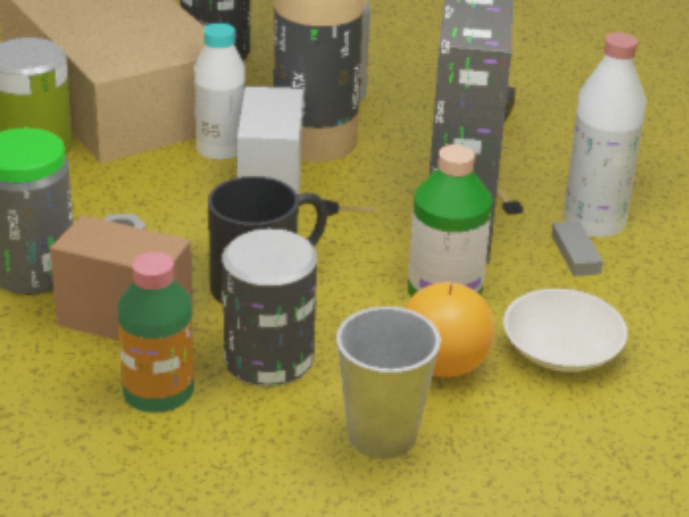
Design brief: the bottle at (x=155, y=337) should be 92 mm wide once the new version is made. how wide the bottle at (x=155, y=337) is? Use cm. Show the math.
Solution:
Distance from the camera: about 107.2 cm
Opposite edges: (120, 333), (191, 331)
Apparent size = sqrt((191 - 120)^2 + (333 - 331)^2) = 71 px
Focal length: about 1400 px
Actual size = distance from the camera * apparent size / focal length = 107.2 * 71 / 1400 = 5.4 cm
